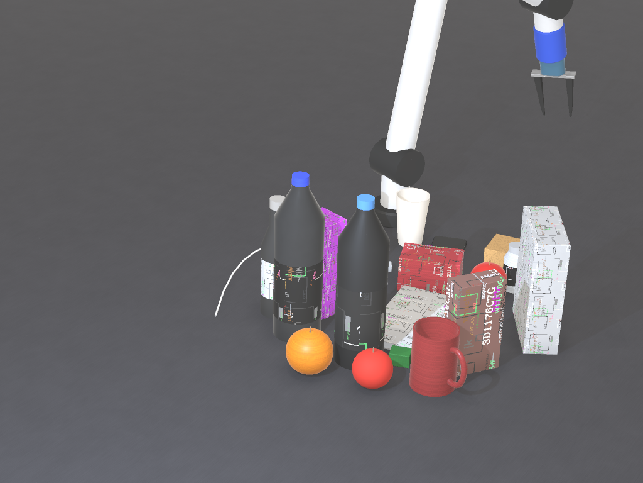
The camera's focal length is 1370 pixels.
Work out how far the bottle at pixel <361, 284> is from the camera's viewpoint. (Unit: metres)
About 2.31 metres.
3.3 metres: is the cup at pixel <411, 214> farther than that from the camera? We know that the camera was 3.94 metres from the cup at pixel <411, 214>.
Yep.
